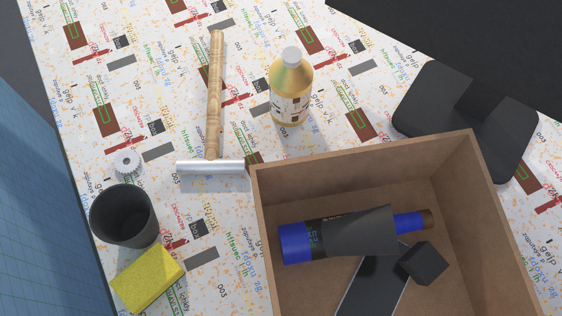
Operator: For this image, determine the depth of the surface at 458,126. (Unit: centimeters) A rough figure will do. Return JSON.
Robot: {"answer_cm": 79}
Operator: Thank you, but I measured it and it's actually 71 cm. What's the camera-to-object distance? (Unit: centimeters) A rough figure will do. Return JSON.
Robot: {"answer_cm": 71}
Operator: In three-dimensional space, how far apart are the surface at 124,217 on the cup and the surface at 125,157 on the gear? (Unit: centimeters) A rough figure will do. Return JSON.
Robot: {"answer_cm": 9}
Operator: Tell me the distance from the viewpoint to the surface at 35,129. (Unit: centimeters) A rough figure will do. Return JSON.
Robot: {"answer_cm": 139}
